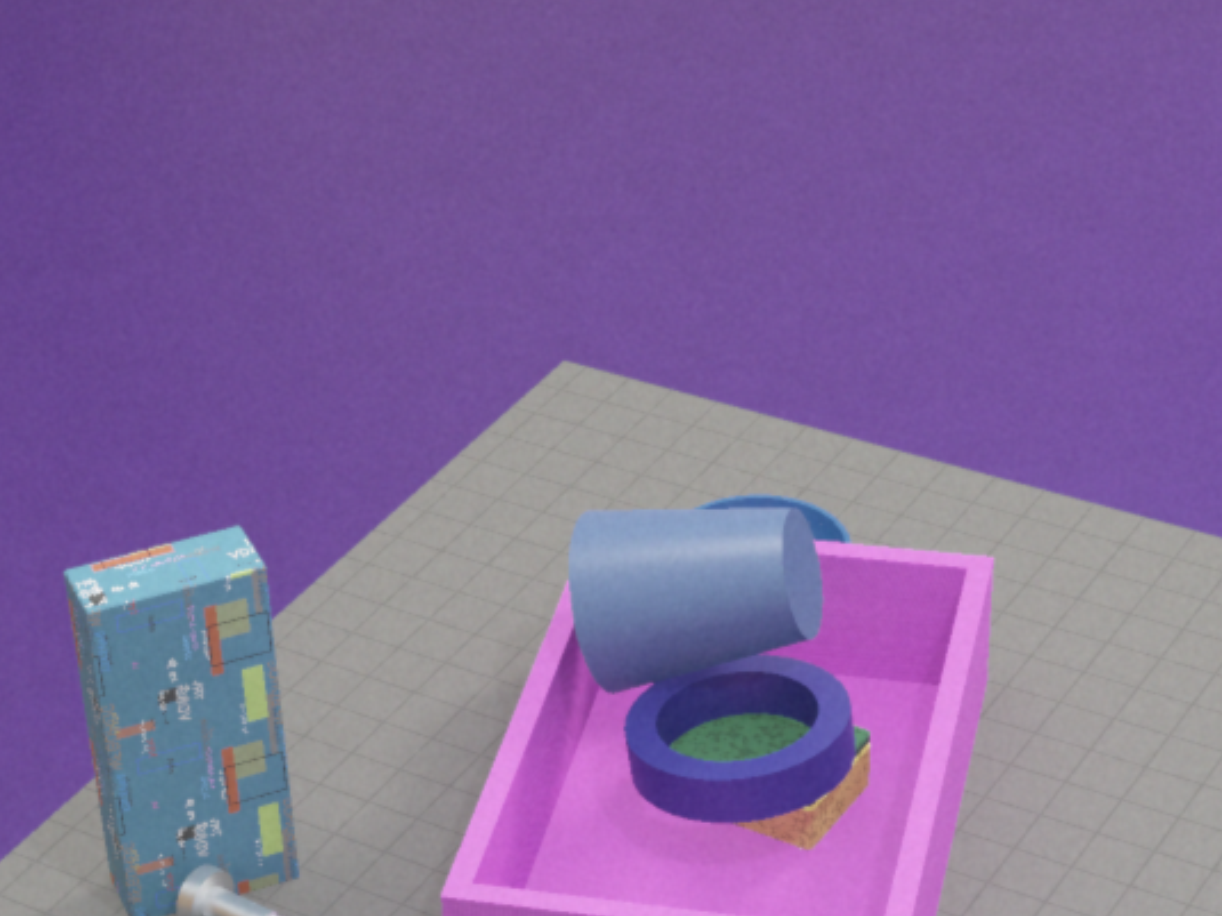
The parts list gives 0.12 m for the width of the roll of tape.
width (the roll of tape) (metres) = 0.12
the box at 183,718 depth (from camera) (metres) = 1.71
